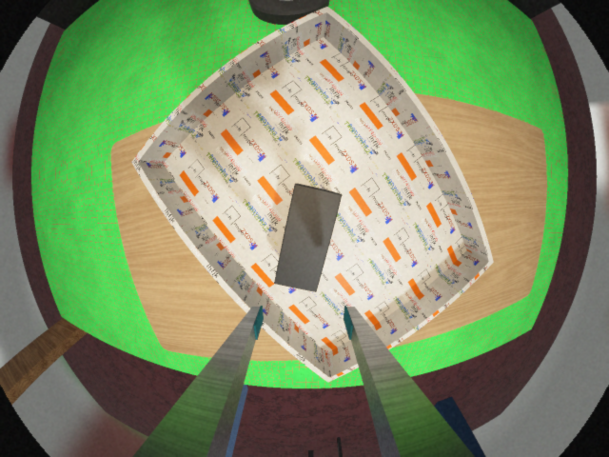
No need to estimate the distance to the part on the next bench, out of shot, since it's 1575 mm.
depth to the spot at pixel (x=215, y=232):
197 mm
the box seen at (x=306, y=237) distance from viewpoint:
145 mm
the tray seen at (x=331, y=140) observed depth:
179 mm
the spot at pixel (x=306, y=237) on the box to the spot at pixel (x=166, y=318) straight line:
233 mm
